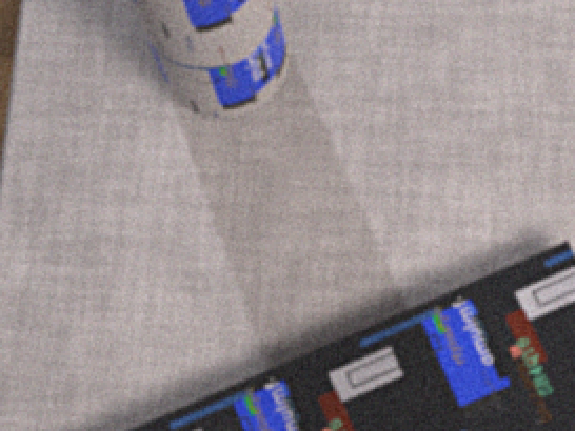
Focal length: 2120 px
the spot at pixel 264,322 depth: 85.7 centimeters
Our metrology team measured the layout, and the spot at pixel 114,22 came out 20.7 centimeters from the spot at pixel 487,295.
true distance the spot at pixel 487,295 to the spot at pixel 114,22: 20.7 centimeters
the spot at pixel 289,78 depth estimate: 91.1 centimeters
